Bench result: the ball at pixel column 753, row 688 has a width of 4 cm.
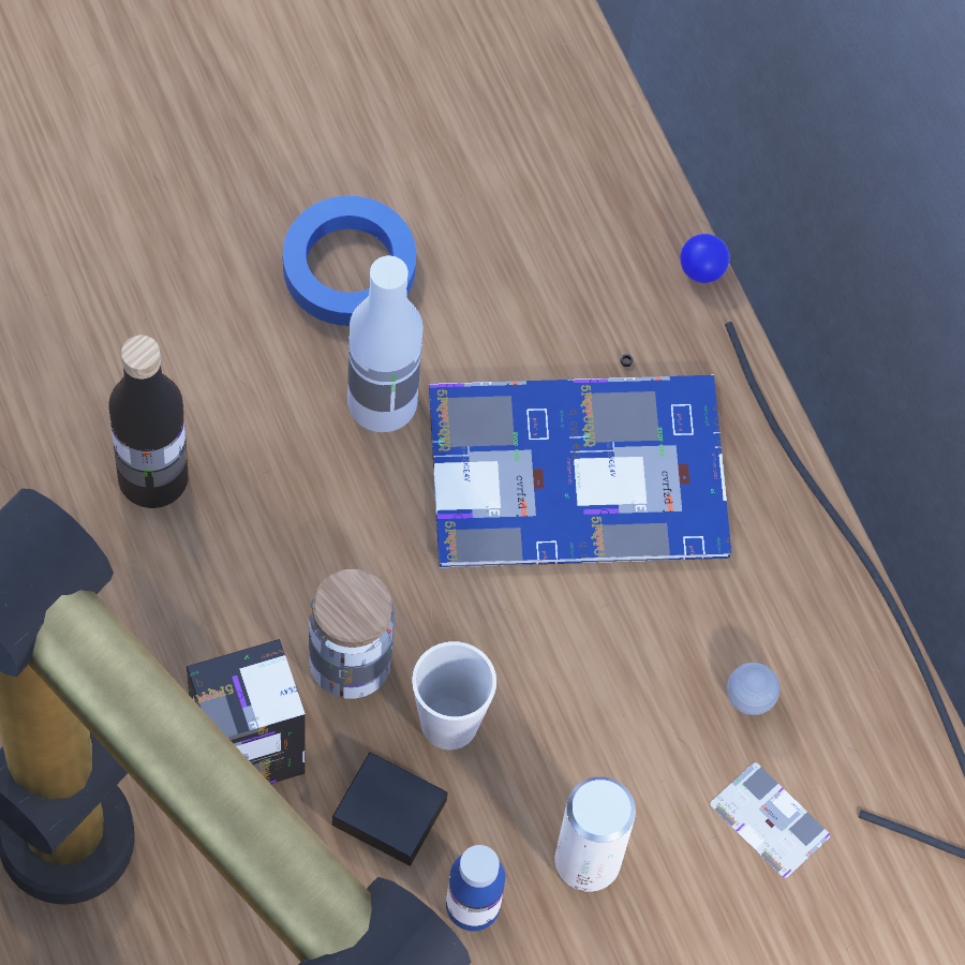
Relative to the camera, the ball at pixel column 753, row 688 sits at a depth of 251 cm.
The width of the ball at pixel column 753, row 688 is 4 cm.
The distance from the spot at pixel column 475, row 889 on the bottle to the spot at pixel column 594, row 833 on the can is 10 cm.
